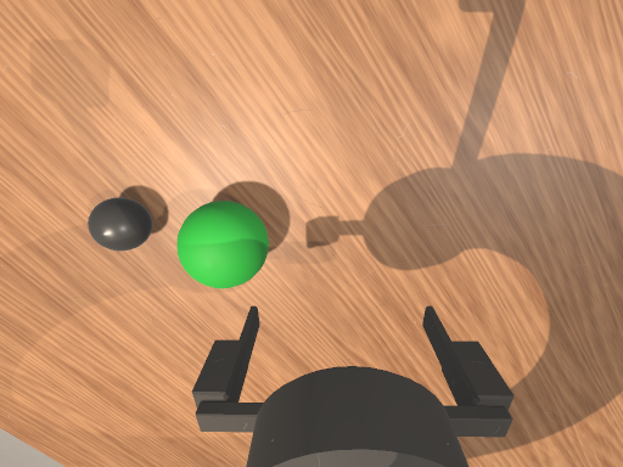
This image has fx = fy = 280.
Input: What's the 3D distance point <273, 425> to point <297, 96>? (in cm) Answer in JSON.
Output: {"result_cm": 19.7}
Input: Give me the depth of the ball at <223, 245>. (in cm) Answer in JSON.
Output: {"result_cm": 18.2}
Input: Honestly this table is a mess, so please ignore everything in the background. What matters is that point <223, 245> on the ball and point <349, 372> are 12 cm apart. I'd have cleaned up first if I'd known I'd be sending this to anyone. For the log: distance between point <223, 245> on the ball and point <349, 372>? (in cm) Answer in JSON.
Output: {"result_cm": 12}
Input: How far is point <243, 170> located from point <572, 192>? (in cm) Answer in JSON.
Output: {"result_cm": 26.5}
